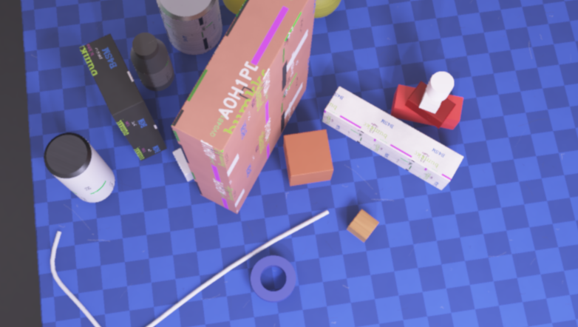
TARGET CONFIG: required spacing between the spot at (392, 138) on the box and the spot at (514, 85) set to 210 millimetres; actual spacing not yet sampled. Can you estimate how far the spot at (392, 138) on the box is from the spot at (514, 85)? 201 millimetres
